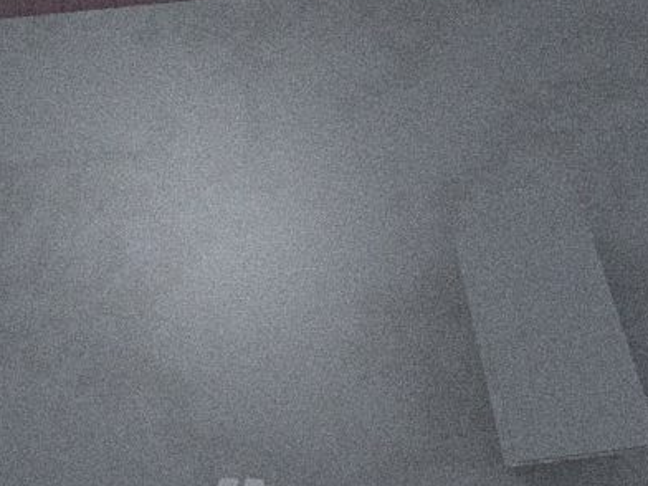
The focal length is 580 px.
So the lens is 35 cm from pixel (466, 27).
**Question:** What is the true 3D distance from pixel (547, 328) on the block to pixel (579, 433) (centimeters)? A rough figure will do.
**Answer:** 4

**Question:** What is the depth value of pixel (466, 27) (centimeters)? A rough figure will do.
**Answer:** 35

